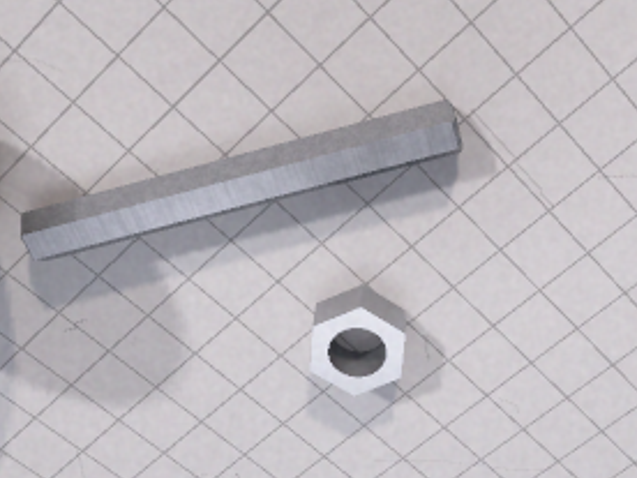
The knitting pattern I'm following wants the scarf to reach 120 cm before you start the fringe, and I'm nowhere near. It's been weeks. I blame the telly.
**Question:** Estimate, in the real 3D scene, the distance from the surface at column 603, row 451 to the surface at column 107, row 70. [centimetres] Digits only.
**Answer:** 11.5

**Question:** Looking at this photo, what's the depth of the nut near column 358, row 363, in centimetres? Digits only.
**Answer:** 18.7

